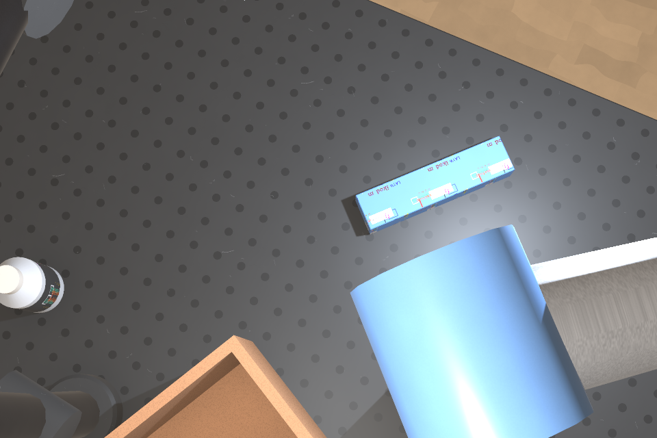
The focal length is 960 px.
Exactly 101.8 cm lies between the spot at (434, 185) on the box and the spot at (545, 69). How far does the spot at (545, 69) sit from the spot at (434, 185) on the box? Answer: 101.8 cm
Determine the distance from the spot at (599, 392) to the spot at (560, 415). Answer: 73.6 cm
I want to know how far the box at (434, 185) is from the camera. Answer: 121.1 cm
